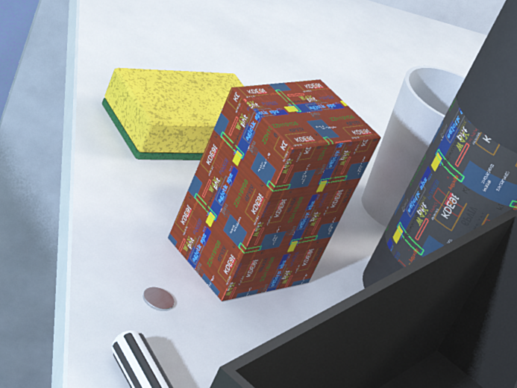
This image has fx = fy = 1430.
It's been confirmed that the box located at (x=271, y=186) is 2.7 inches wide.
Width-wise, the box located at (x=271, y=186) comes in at 2.7 inches.
